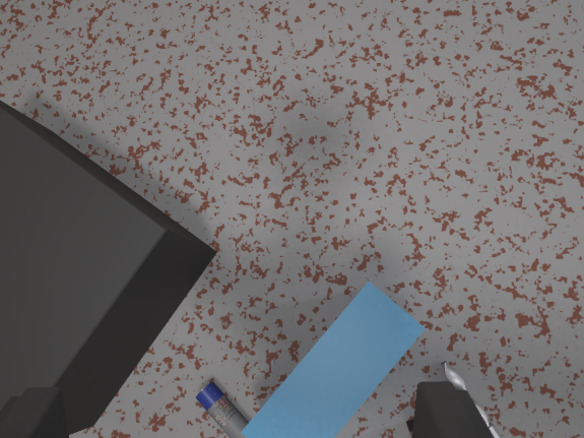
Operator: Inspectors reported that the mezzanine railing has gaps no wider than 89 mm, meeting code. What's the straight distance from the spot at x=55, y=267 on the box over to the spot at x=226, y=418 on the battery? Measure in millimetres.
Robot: 132 millimeters
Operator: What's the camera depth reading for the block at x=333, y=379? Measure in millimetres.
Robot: 259 millimeters
